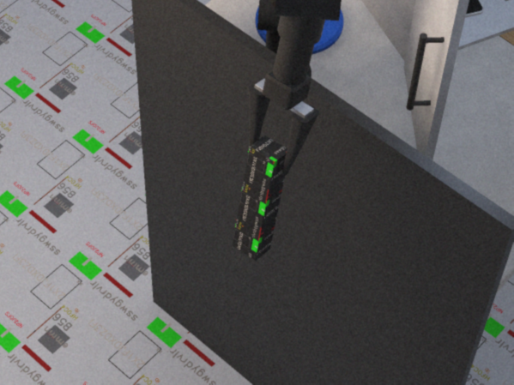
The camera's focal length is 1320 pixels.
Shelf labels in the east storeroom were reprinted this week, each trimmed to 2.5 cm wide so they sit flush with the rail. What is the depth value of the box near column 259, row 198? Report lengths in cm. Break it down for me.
Real span ≈ 5.5 cm
Endpoints: (241, 194), (278, 201)
Span in pixels = √((278 − 241)² + (201 − 194)²) = 38 px
Depth = focal length × real span ÷ span in pixels = 1320 × 5.5 ÷ 38 = 191.1 cm
